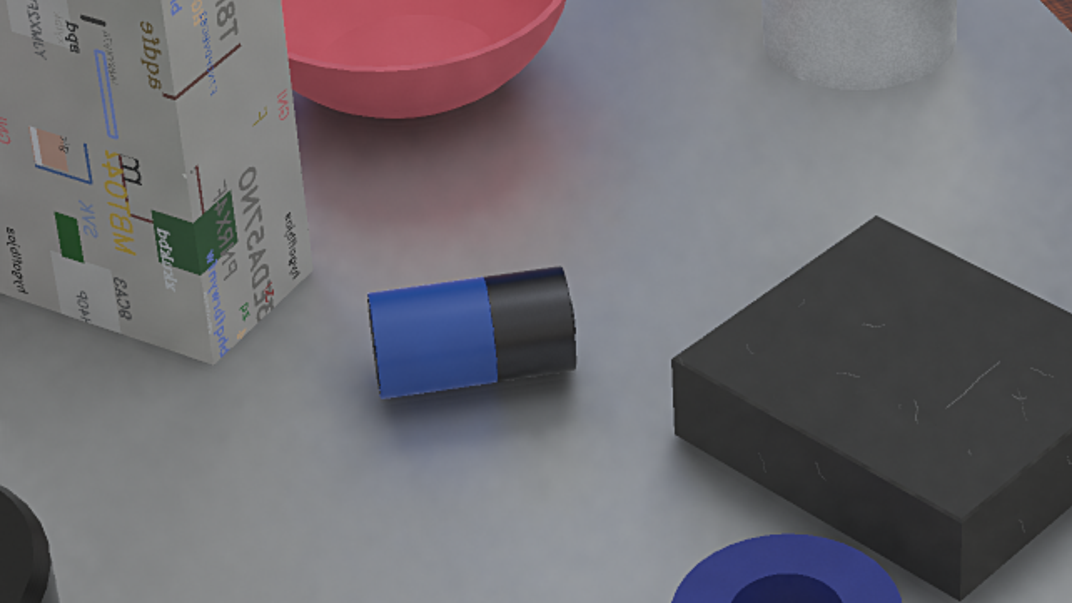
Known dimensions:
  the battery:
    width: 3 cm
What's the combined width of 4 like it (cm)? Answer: 12 cm
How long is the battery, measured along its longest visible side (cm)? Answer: 5.8 cm
